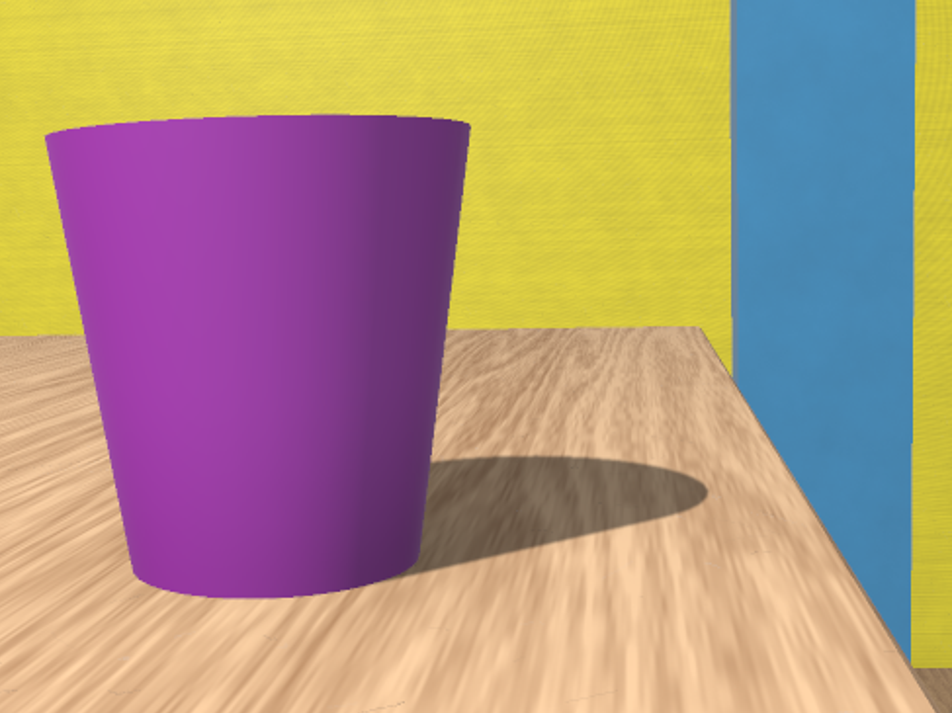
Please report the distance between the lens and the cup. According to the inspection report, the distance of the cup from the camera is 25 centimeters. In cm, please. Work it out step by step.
Depth ≈ 25.0 cm (as stated)
Answer: 25.0 cm
